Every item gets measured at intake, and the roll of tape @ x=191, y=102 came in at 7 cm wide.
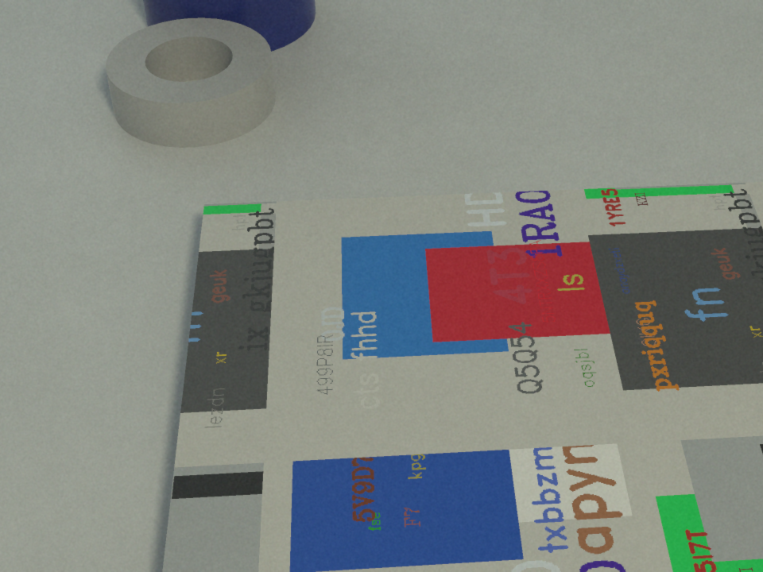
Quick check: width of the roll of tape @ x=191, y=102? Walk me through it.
Real size = 7.0 cm, as given
So the width is 7.0 cm.
